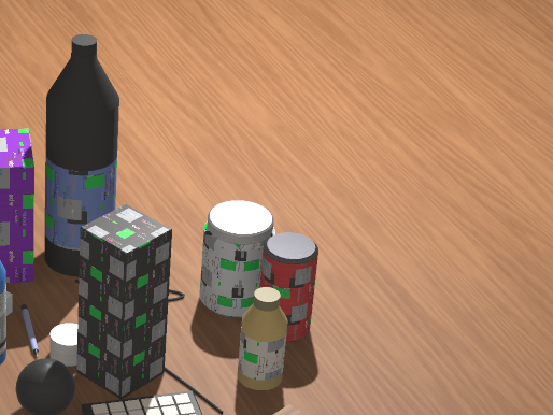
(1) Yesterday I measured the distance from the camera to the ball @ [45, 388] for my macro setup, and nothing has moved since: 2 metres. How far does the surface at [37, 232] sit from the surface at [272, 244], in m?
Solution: 0.37
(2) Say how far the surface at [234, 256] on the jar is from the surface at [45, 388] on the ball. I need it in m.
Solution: 0.31
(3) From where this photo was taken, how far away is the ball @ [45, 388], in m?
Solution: 2
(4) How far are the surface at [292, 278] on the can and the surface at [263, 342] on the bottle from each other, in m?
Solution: 0.1
